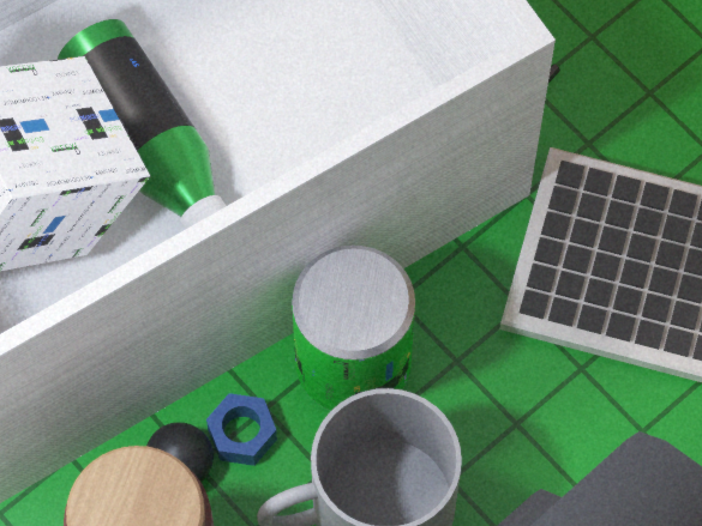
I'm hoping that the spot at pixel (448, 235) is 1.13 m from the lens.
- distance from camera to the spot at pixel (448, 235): 1.62 m
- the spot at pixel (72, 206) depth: 1.5 m
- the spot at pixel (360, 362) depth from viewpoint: 1.49 m
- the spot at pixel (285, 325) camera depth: 1.59 m
